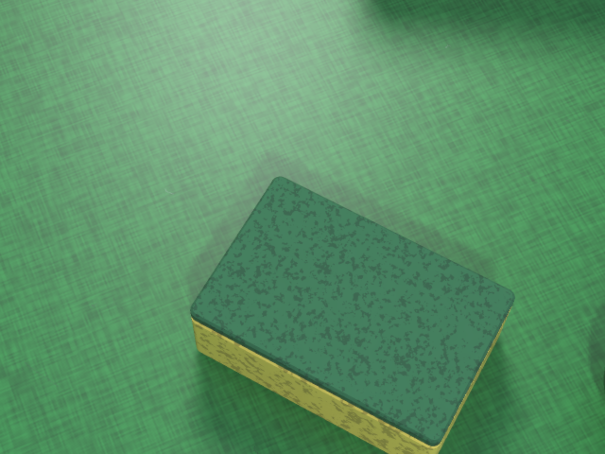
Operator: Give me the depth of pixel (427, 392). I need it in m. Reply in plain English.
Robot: Its depth is about 0.461 meters.
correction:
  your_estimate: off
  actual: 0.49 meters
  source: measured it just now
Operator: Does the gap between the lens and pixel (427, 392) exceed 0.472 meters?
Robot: yep
